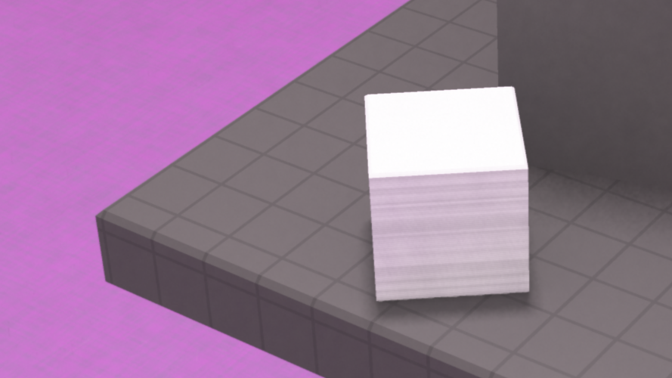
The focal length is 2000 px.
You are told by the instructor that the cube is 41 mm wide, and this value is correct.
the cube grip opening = 41 mm
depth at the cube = 522 mm
